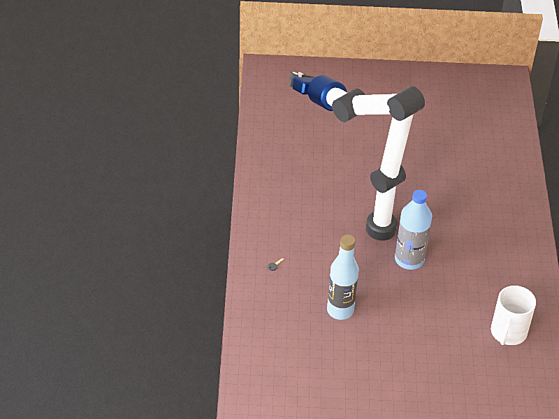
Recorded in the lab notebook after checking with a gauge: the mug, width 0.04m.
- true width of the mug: 0.04m
